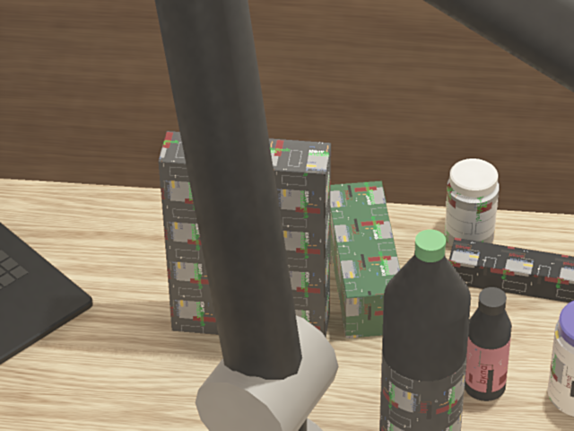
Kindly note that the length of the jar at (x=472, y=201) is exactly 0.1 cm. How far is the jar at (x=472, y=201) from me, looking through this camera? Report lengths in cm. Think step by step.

0.1 cm can't be right, so I'll go by the picture.
Actual size ~ 9.6 cm
Endpoints: (469, 239), (474, 159)
Size in pixels = sqrt((474 - 469)**2 + (239 - 159)**2) = 80 px
Focal length ~ 1840 px
Distance from the camera = focal length * actual size / size in pixels = 1840 * 9.6 / 80 = 220.8 cm
